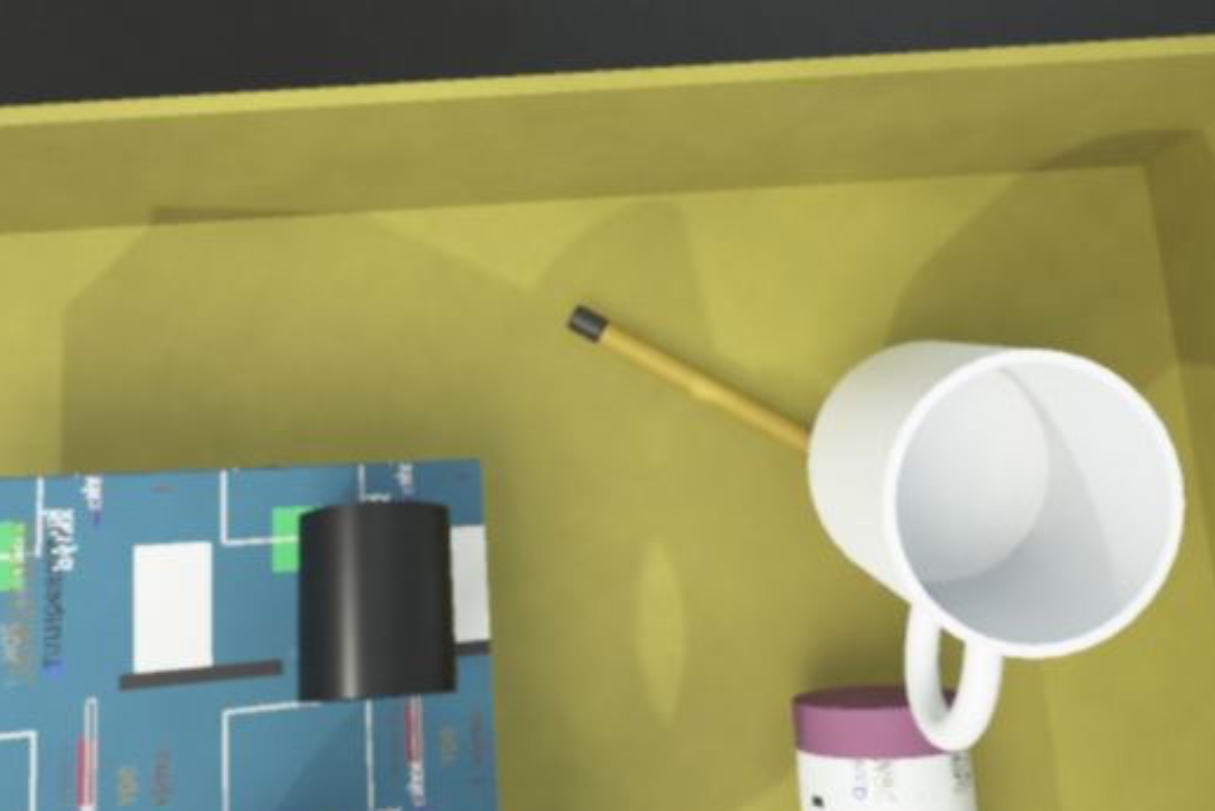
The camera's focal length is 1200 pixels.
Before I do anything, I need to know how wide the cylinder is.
Approximately 4.3 cm

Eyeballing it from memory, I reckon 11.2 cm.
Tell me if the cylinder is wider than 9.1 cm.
No

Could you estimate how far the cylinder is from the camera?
Approximately 32.3 cm

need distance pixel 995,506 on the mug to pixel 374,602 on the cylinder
Approximately 20.9 cm

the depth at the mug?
Approximately 39.8 cm

